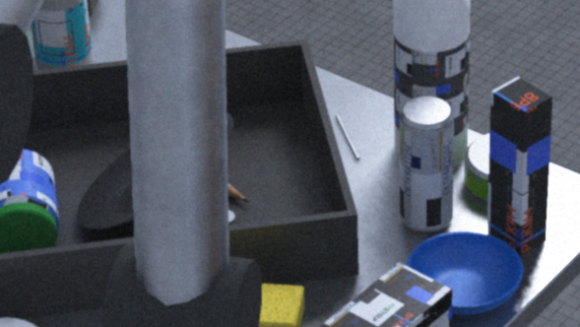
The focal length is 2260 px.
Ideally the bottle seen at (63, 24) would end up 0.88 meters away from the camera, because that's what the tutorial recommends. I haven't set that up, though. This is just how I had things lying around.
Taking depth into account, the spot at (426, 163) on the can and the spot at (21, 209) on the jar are 0.39 meters apart.
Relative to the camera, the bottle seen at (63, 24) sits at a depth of 2.42 meters.
